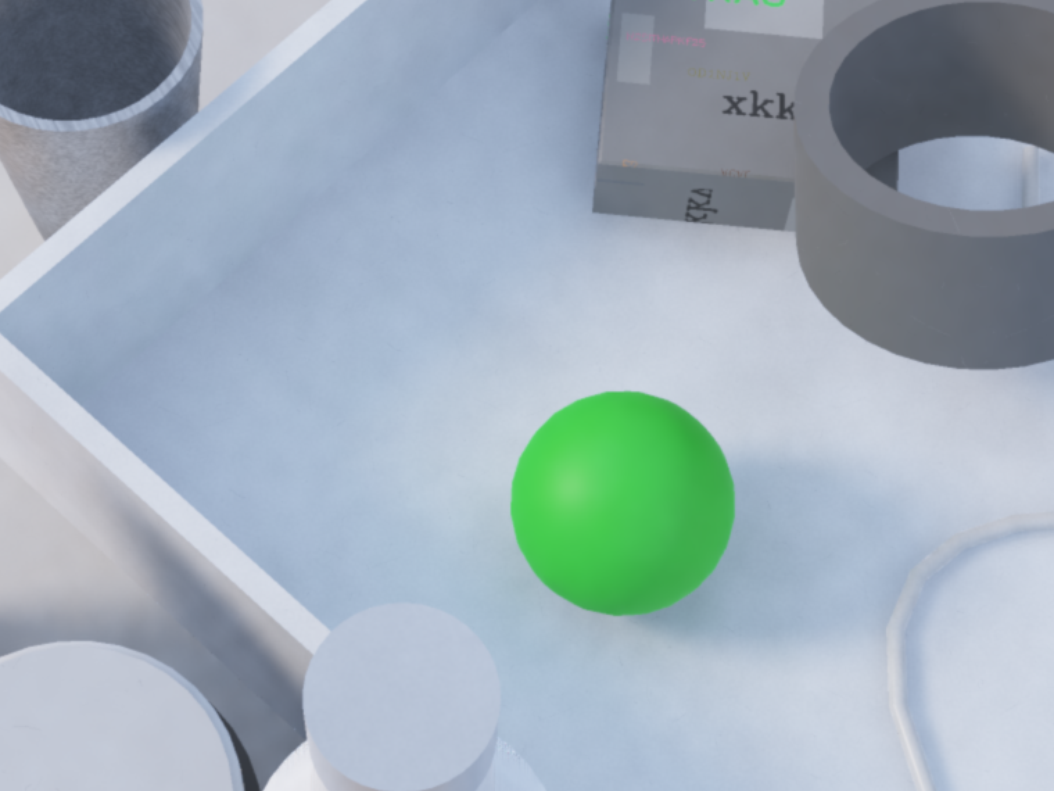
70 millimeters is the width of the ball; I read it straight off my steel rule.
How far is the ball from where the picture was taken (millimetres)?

about 707 millimeters

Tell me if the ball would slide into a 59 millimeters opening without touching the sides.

no

